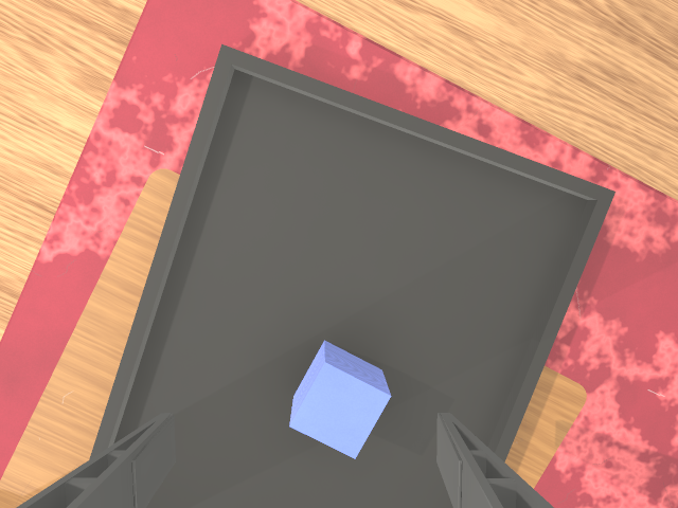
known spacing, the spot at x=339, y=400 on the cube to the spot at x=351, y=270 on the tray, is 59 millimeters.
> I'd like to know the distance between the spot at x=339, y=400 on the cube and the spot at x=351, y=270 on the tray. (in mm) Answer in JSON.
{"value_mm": 59}
